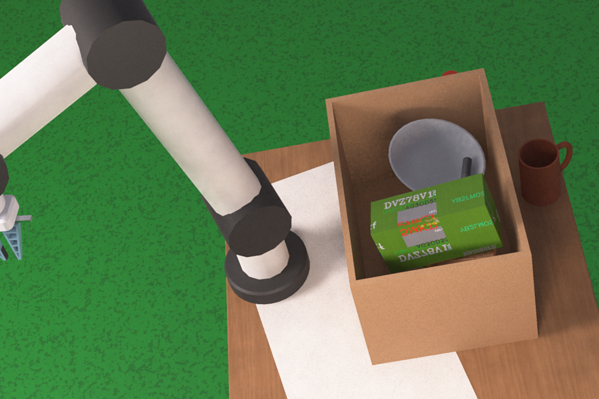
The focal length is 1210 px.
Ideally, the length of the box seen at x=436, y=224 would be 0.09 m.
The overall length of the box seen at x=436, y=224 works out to 0.18 m.
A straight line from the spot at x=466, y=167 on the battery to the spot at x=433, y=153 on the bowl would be 0.07 m long.
